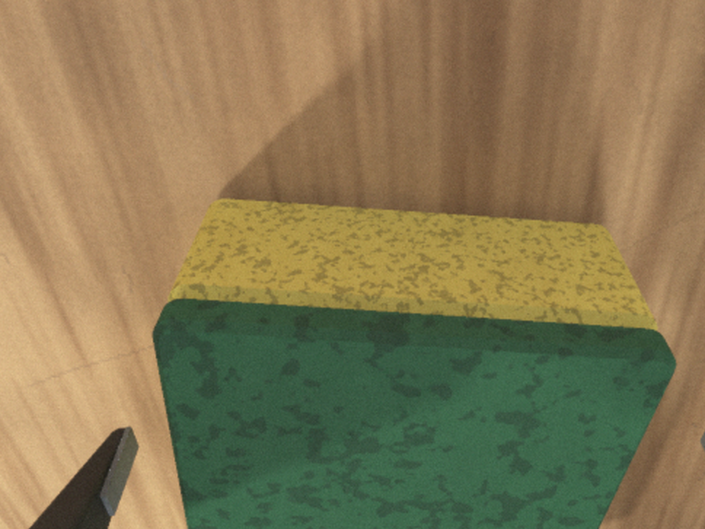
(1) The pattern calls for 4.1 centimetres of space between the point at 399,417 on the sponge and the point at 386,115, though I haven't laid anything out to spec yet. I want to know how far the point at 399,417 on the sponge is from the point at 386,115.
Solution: About 4.3 centimetres
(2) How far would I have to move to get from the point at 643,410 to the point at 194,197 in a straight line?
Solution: About 7.3 centimetres
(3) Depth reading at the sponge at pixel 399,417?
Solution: About 8.4 centimetres
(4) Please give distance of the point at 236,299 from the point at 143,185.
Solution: About 3.2 centimetres
